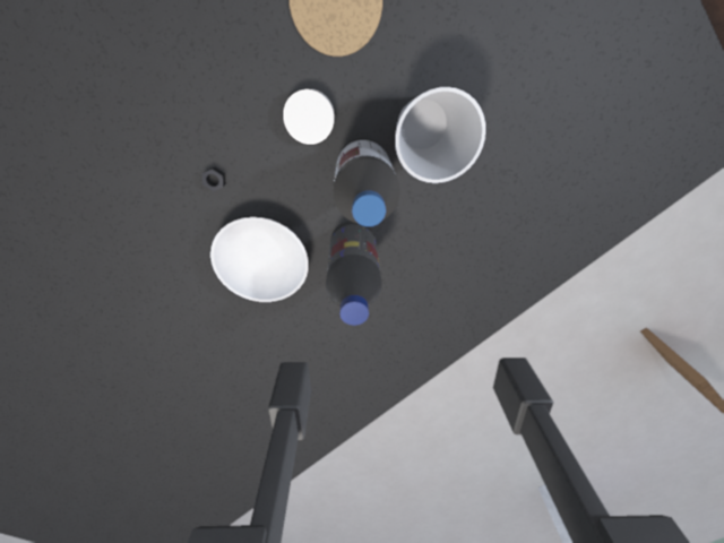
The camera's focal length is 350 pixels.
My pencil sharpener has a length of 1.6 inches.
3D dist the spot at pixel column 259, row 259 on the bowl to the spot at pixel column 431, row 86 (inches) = 13.1
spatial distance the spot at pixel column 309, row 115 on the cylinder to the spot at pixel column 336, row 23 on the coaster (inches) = 3.9
